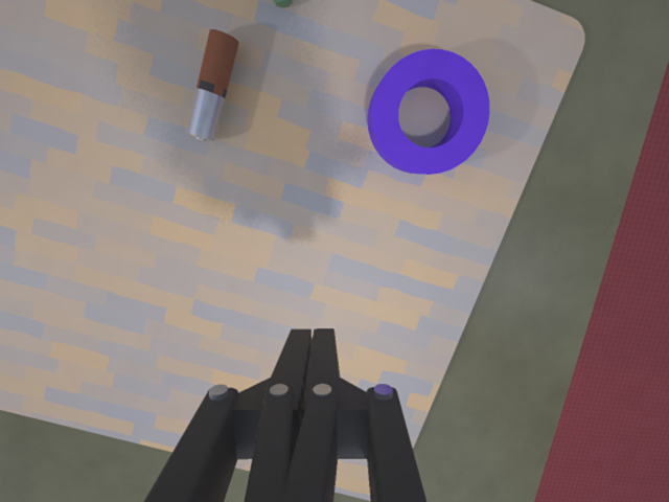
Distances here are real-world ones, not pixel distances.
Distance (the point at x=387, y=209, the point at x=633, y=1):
16.6 cm
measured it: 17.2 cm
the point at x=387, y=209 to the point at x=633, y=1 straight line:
17.2 cm
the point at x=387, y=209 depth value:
21.7 cm
